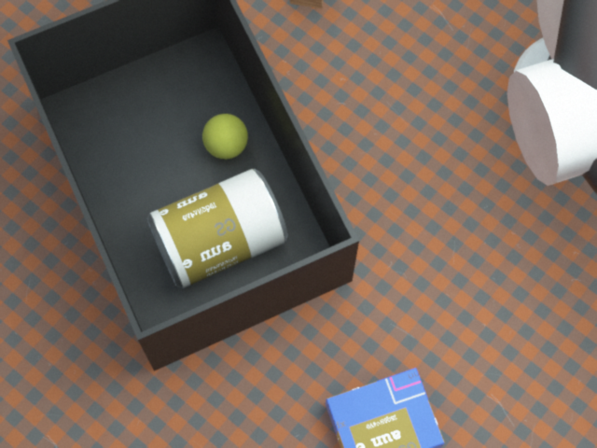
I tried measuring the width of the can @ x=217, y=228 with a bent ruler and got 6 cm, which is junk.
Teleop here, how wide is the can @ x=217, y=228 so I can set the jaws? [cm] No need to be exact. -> 7 cm
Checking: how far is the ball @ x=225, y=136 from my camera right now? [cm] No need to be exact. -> 109 cm
